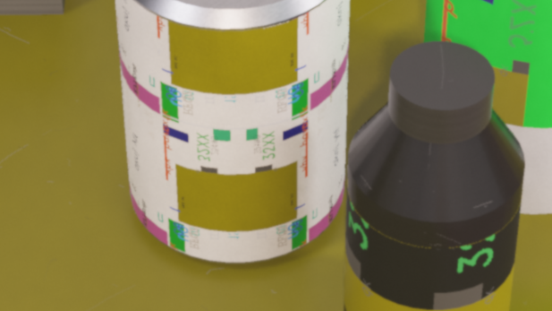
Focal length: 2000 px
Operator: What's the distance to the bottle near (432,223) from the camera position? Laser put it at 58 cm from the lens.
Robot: 58 cm
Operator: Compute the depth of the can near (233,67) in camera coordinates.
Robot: 60.6 cm
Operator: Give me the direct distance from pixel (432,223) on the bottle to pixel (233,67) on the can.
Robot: 7.9 cm
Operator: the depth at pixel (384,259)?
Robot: 59.8 cm
